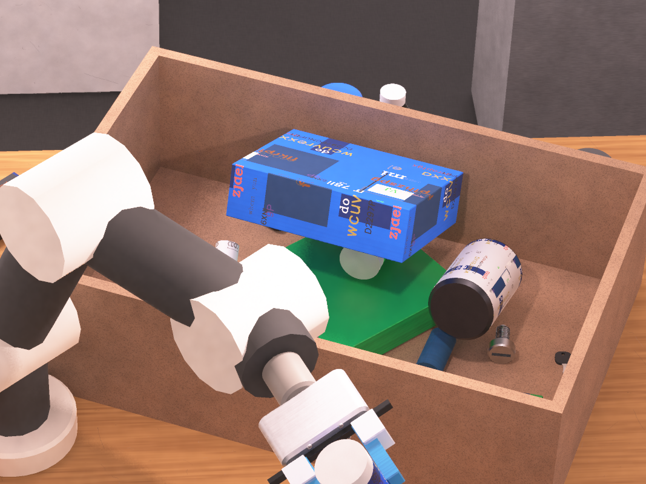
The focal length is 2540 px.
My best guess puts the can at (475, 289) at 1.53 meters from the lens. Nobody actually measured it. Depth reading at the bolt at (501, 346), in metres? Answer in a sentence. The z-distance from the camera to the bolt at (501, 346) is 2.77 meters.
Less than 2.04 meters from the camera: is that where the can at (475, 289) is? no
